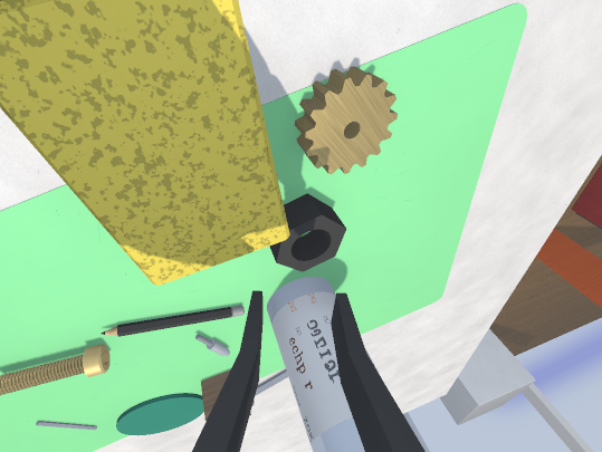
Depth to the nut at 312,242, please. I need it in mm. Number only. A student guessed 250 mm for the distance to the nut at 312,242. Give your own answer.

185

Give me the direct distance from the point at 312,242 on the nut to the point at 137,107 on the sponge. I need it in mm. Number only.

124

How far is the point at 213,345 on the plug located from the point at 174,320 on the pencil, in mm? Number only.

49

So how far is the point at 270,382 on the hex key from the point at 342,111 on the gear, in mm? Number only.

299

